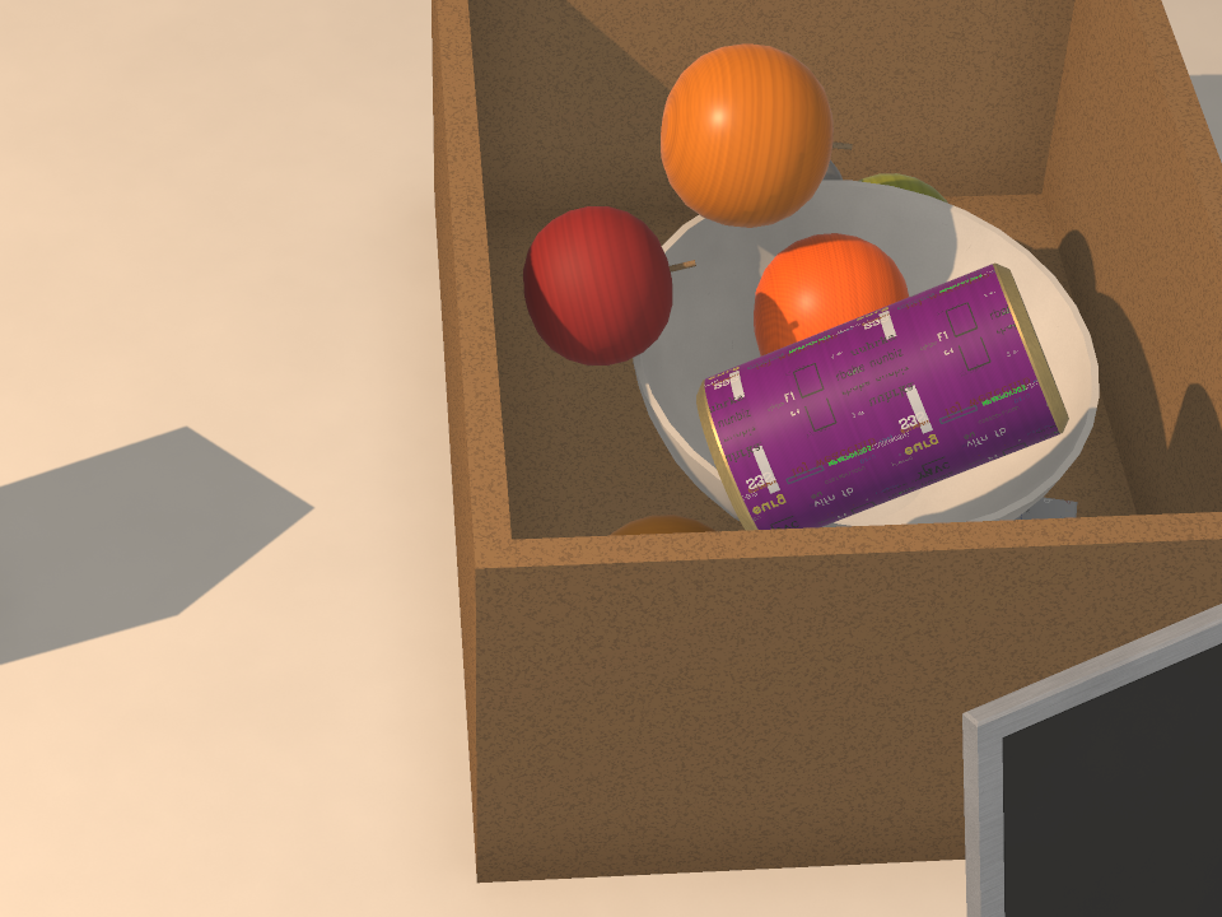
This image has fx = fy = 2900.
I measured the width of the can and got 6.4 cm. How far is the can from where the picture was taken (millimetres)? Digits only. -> 1017
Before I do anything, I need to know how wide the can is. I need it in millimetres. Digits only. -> 64
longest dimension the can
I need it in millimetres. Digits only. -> 121
